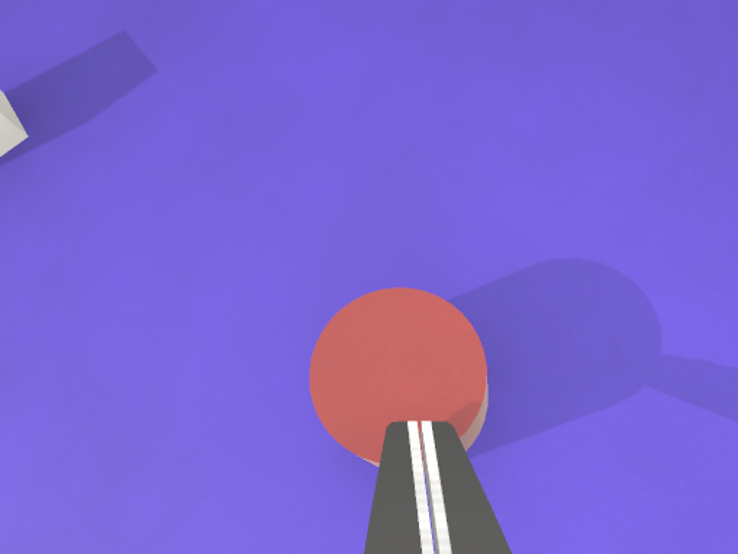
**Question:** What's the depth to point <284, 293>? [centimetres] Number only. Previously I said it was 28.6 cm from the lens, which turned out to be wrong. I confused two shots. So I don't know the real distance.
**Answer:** 15.8

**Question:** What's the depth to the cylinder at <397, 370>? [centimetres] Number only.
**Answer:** 11.9

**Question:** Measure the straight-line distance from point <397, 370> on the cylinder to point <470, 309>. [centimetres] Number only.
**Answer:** 3.5

